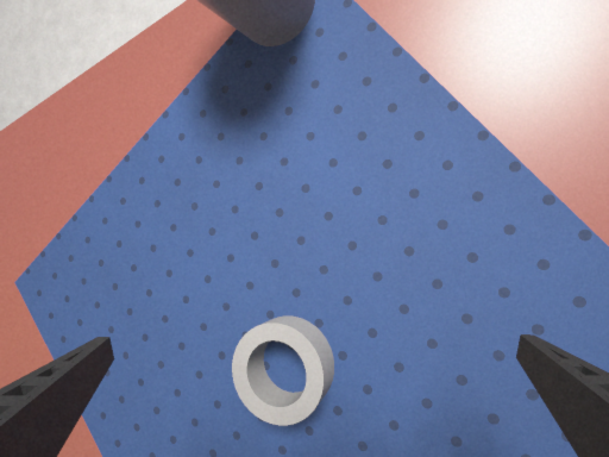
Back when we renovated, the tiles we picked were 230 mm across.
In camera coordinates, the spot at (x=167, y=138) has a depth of 234 mm.
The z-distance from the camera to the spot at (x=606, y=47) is 159 mm.
